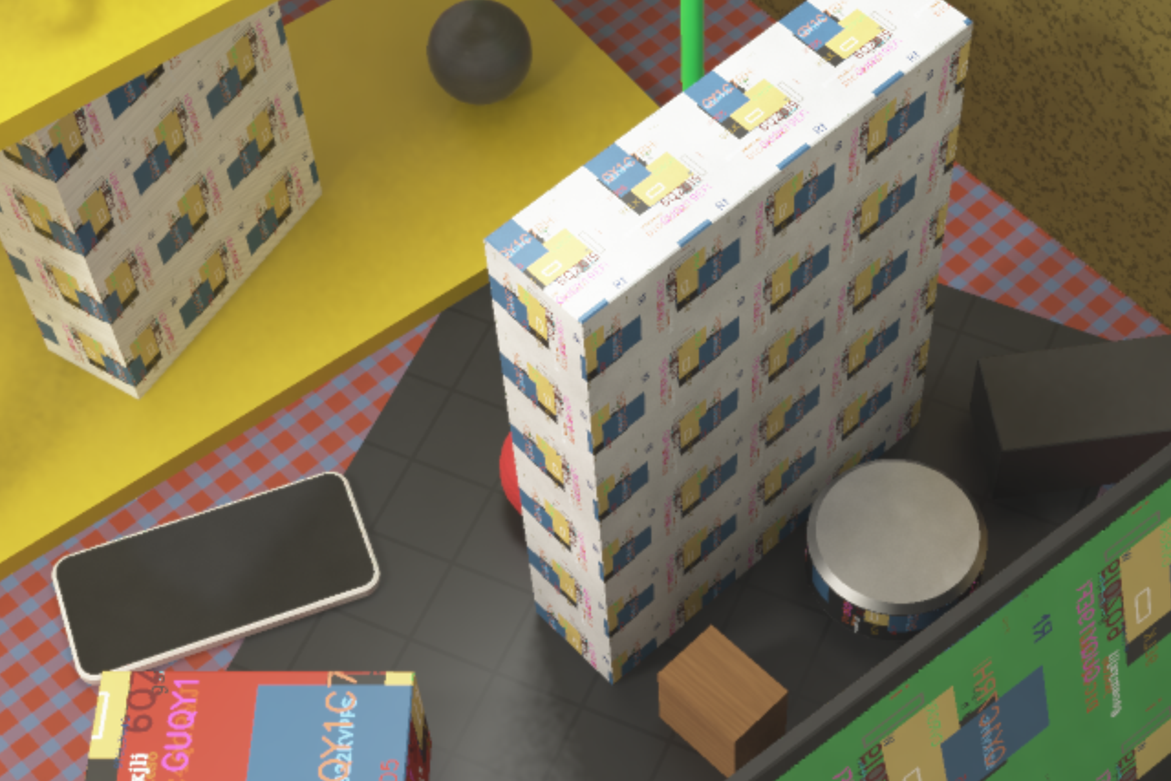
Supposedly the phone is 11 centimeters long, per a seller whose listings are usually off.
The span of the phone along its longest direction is 15 centimeters.
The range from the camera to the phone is 110 centimeters.
